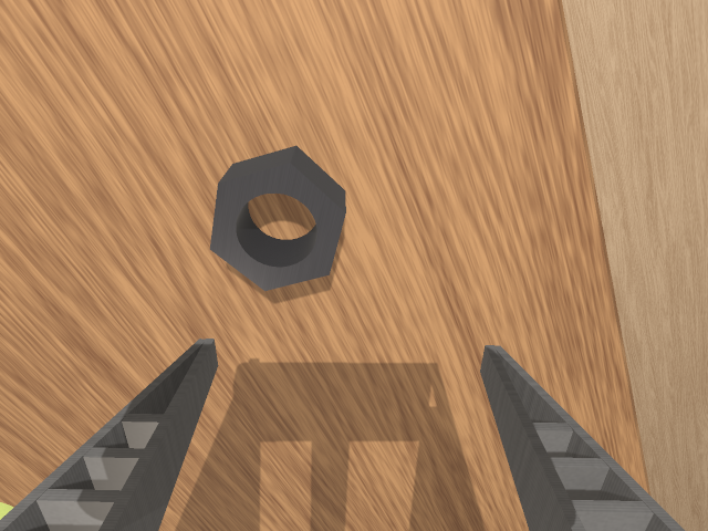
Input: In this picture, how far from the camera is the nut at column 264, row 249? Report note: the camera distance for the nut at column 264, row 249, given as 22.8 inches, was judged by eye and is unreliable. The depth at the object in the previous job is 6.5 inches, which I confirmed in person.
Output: 6.1 inches
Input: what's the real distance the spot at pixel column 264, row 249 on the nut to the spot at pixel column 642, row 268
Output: 48.2 inches
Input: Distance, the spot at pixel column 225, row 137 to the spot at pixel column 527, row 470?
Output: 4.9 inches
